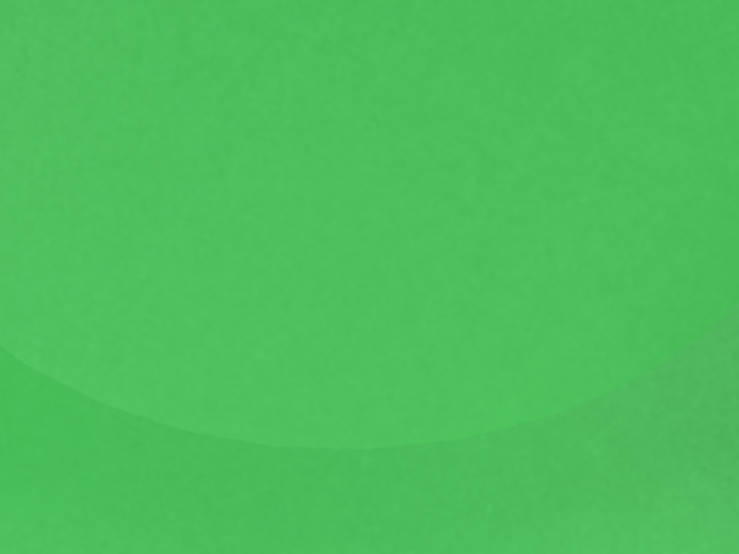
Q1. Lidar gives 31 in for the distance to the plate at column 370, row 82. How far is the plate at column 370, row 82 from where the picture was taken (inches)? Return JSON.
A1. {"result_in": 31}

